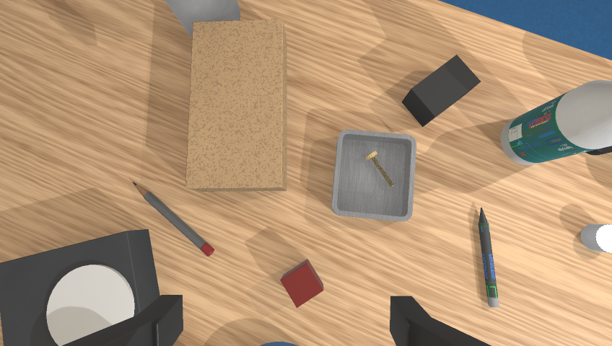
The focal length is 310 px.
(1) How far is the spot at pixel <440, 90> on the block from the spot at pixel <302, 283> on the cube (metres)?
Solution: roughly 0.253 m
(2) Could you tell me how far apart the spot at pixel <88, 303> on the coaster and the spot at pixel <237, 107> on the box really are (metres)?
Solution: roughly 0.251 m
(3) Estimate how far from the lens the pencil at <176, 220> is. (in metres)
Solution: roughly 0.363 m
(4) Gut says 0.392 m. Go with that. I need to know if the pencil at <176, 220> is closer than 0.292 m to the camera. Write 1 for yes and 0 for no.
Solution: 0
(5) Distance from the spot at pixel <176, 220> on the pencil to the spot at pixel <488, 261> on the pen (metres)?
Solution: roughly 0.351 m
